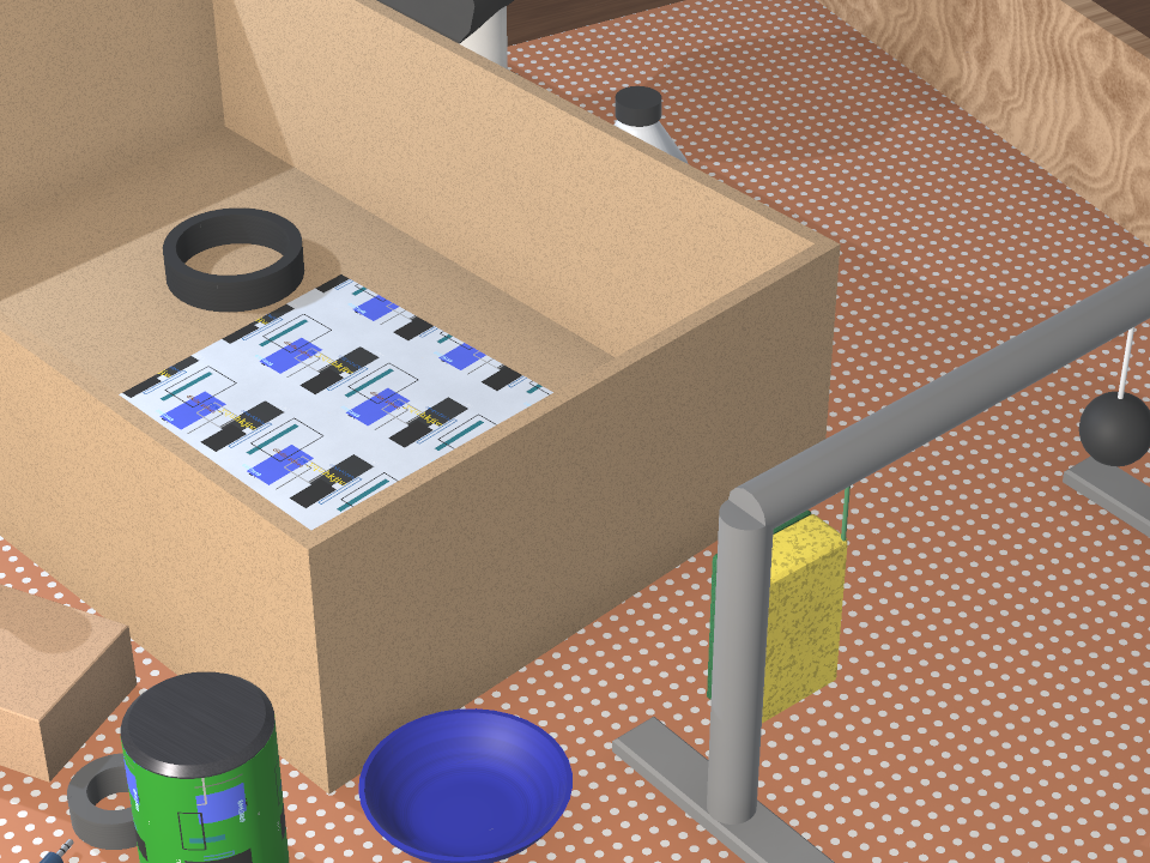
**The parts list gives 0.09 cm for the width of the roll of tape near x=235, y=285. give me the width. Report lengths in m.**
I think there's been a mix-up: it looks like 0.09 m, not 0.09 cm.

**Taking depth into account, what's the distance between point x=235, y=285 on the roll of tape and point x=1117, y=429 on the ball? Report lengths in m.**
0.62 m.

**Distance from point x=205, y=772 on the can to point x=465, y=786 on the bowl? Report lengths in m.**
0.18 m.

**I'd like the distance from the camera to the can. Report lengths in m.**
1.2 m.

